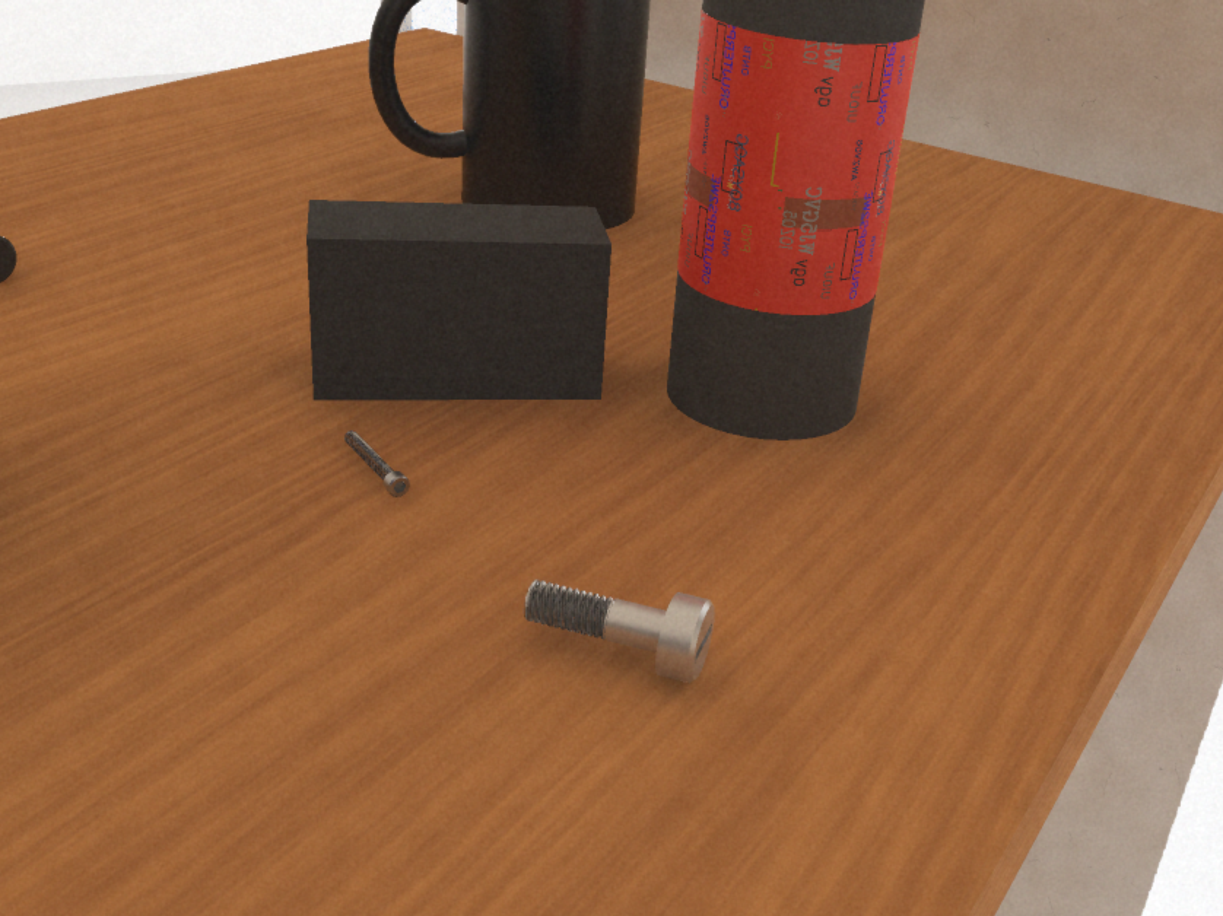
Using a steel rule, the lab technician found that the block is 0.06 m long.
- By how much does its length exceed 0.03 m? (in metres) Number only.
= 0.03
